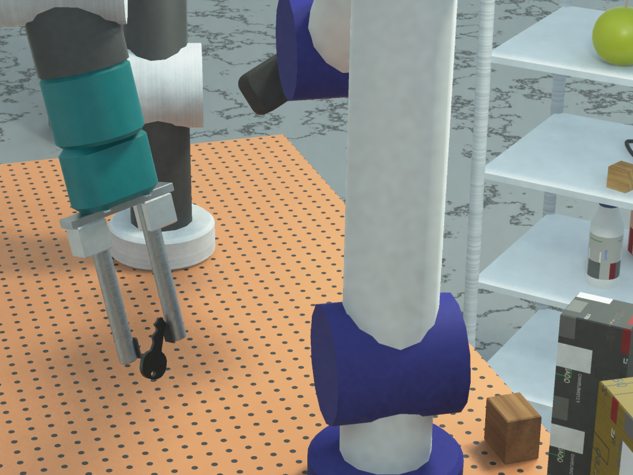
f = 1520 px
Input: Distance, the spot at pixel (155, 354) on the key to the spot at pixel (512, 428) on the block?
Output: 287 mm
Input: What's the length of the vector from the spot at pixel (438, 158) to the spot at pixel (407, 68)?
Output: 72 mm
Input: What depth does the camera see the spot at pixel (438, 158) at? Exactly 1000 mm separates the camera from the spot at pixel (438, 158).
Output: 1000 mm
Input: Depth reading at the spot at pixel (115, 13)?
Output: 978 mm
